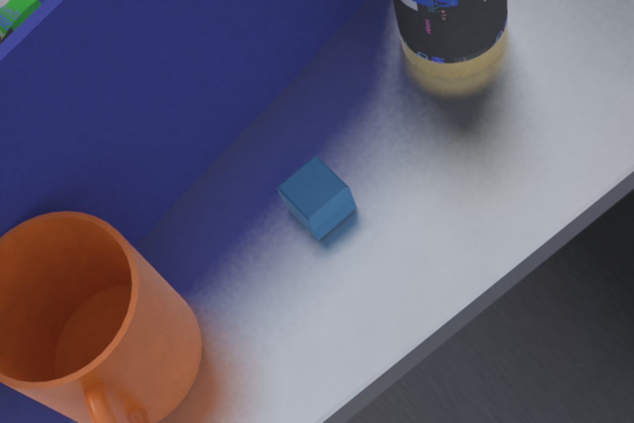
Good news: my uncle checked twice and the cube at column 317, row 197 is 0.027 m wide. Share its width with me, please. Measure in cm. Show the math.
Physical span ≈ 2.7 cm, as given
Answer: 2.7 cm
